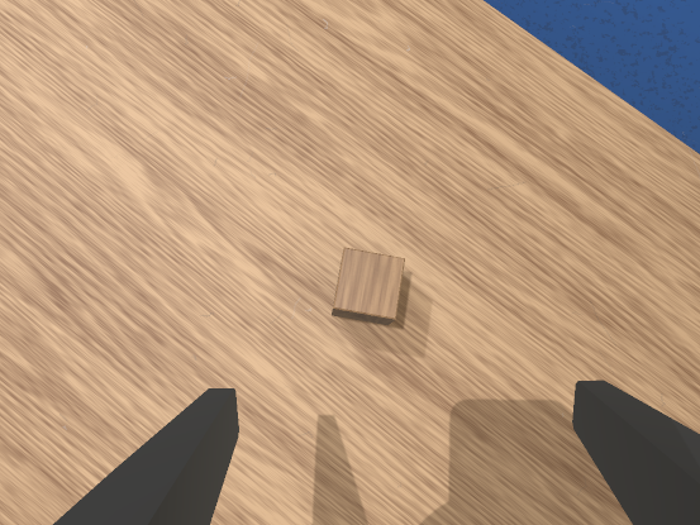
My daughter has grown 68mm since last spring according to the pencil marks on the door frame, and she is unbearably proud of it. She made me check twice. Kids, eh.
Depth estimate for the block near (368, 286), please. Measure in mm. 214mm.
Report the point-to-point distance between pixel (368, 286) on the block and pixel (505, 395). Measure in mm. 83mm.
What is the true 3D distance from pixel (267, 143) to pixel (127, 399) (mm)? 133mm.
